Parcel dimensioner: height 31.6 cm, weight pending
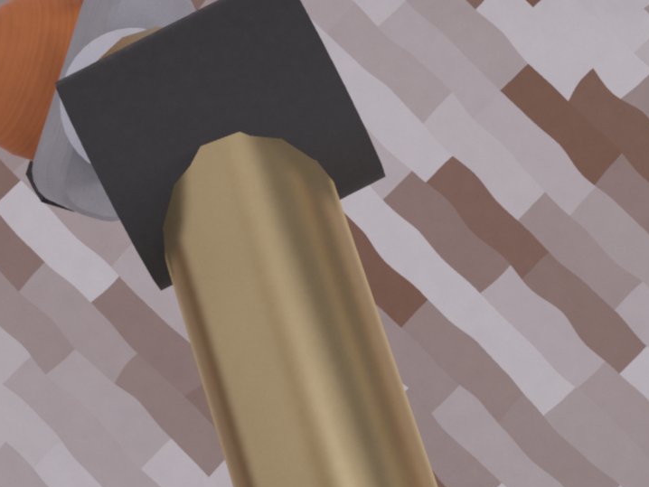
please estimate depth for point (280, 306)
Around 100.5 cm
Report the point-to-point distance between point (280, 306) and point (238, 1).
Around 12.3 cm
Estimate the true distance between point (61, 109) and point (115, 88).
Around 12.2 cm
